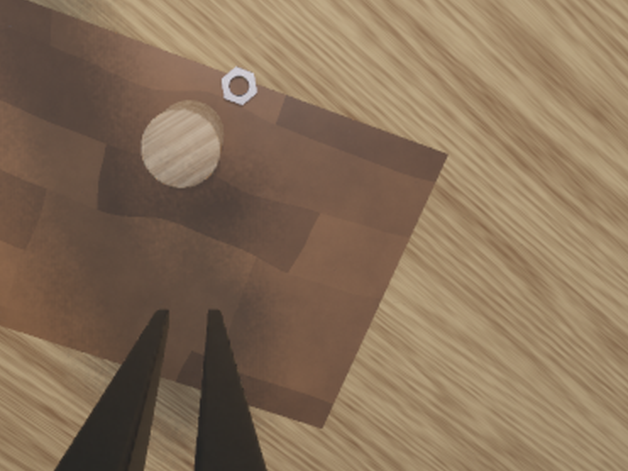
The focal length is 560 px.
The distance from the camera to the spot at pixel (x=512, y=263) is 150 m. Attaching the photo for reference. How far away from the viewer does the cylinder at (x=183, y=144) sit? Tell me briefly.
0.375 m, roughly.
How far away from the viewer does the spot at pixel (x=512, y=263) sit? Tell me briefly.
Roughly 0.519 m. The 150 m figure must have the wrong number or unit.
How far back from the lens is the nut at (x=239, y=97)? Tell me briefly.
Roughly 0.428 m.
